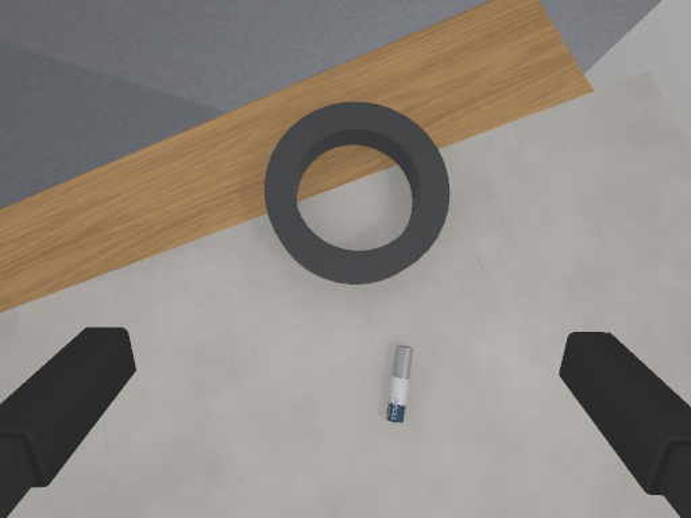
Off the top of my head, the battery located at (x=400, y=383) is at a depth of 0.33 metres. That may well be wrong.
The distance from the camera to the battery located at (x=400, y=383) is 0.25 metres.
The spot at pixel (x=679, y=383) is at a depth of 0.269 metres.
